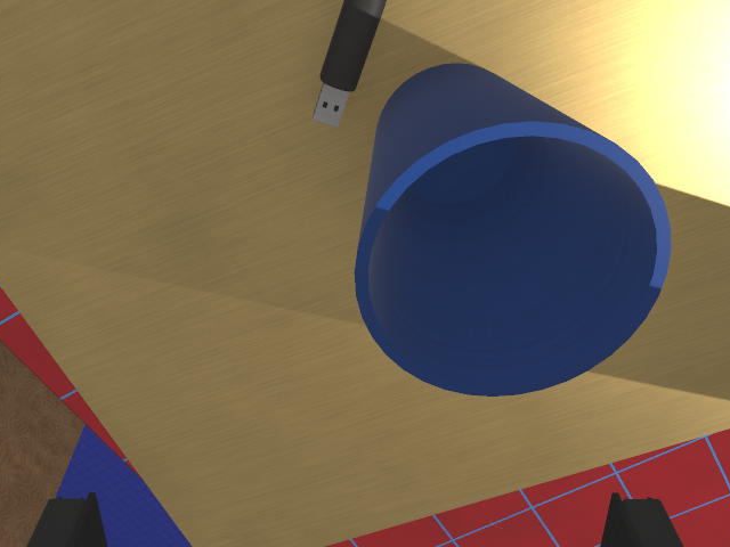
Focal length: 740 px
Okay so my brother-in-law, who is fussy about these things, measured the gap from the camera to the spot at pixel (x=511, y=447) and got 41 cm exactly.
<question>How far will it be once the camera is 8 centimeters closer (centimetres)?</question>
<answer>33</answer>
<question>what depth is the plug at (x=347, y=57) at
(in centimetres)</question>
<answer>28.3</answer>
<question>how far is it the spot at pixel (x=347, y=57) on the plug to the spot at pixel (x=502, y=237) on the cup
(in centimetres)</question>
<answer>9.3</answer>
